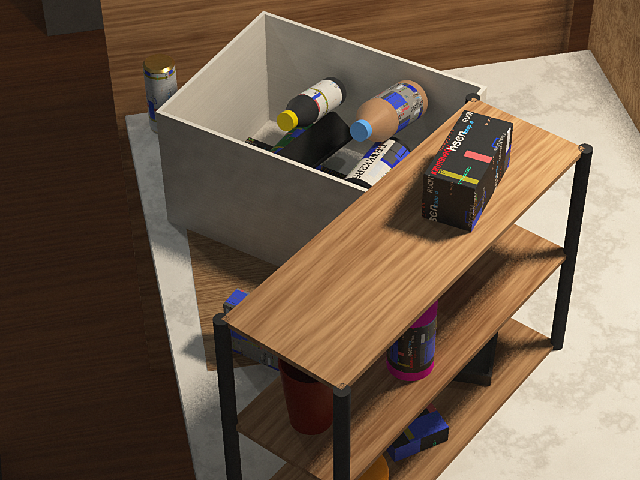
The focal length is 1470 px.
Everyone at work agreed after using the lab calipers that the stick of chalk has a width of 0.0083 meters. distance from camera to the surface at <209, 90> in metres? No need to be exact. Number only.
2.3
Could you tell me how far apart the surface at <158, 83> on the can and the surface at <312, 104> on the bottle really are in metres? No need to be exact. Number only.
0.3
